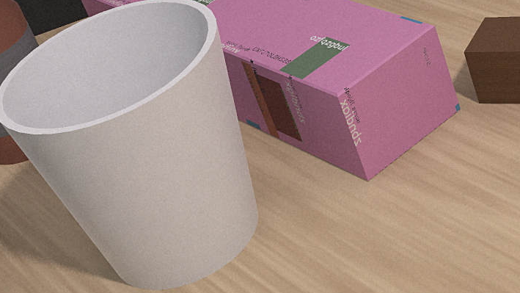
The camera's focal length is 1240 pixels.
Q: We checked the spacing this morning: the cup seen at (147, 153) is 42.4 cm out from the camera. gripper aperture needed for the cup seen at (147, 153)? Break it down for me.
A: Depth = 42.4 cm (from the question)
Endpoints: (66, 206), (229, 80)
Size in pixels = √((229 - 66)² + (206 - 80)²) = 206 px
Real size = depth · size in pixels / focal length = 42.4 · 206 / 1240 = 7.0 cm
